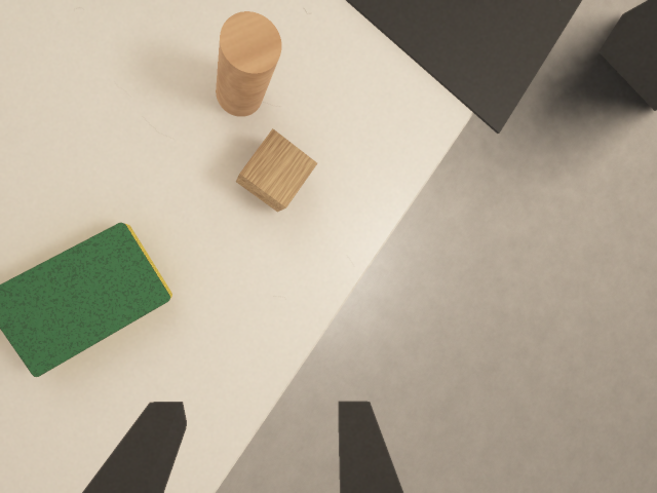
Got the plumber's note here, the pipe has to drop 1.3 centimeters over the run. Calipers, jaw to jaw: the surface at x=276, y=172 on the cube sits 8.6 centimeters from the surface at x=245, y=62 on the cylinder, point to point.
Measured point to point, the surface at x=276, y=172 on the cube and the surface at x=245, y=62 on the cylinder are 8.6 centimeters apart.
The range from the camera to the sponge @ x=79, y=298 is 32.2 centimeters.
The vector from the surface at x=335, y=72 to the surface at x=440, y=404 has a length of 135.4 centimeters.
